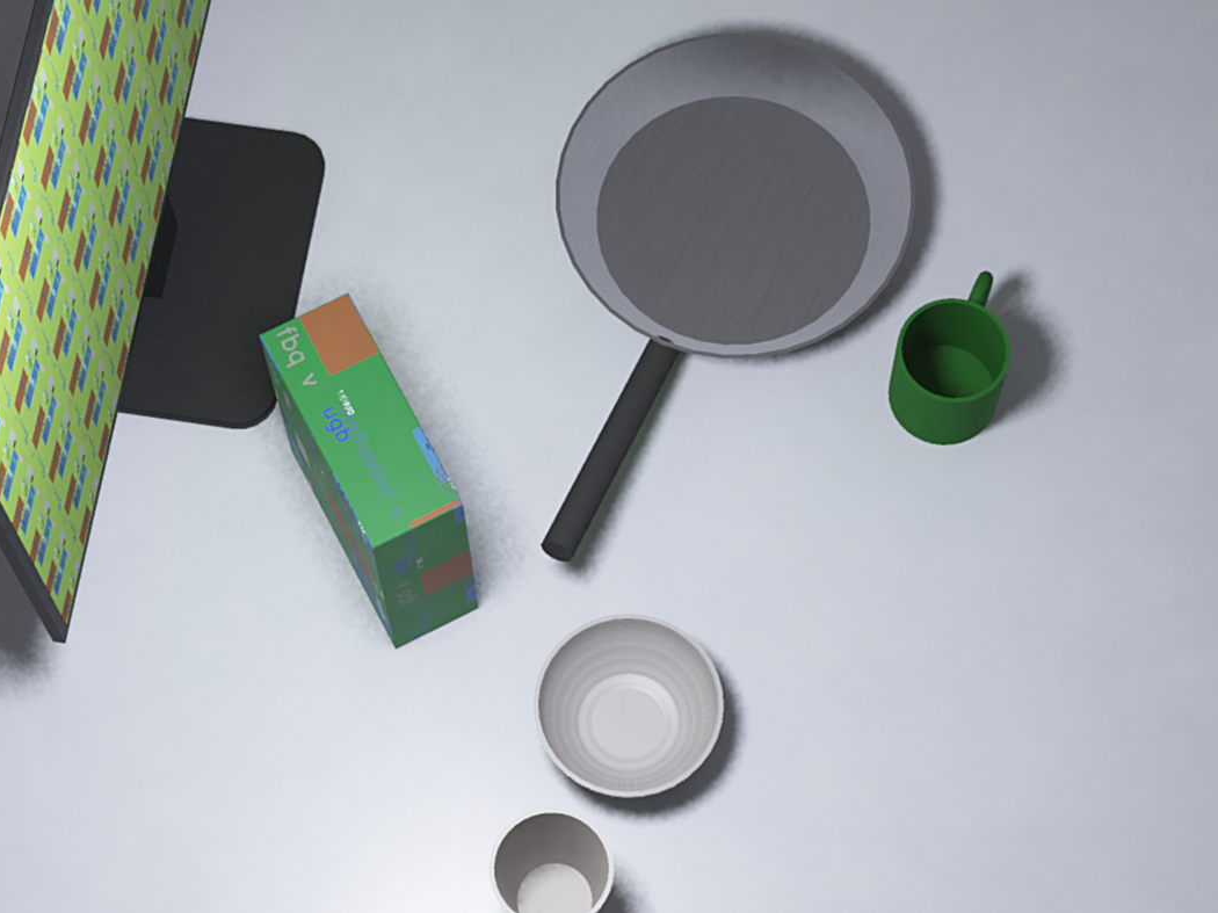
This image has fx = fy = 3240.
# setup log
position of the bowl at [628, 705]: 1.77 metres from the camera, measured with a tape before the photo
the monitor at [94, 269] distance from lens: 1.65 metres
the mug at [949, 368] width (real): 0.06 metres
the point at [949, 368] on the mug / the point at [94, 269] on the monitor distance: 0.5 metres
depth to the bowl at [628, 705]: 1.77 metres
